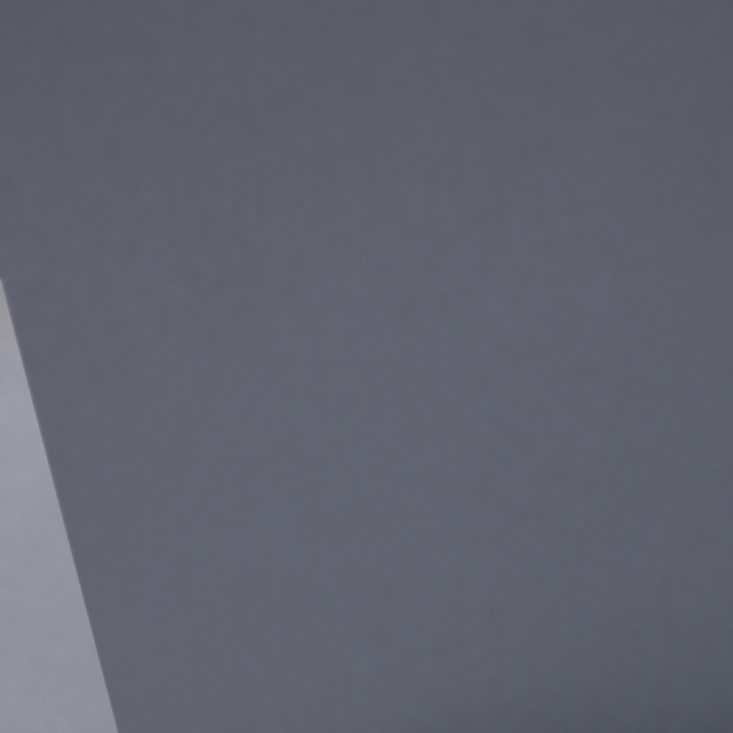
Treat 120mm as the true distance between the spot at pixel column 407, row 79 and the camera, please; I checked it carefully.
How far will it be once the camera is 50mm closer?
It works out to 70mm.
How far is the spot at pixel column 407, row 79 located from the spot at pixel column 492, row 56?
Straight line: 11mm.
